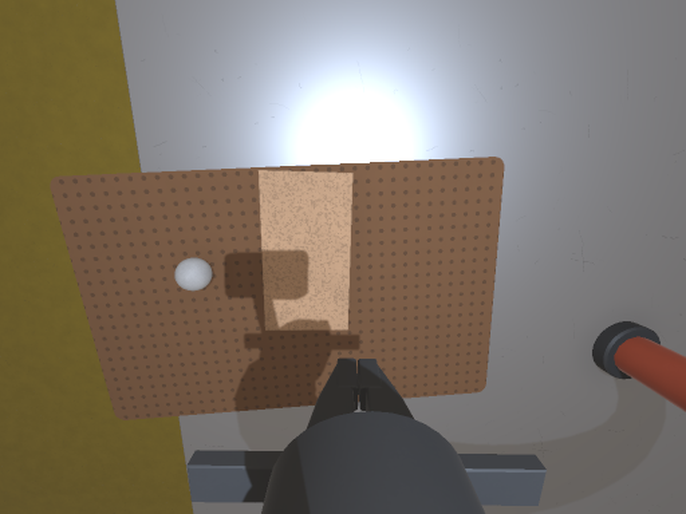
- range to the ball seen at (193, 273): 337 mm
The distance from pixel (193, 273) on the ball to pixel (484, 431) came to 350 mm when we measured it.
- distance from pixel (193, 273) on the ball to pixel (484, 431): 350 mm
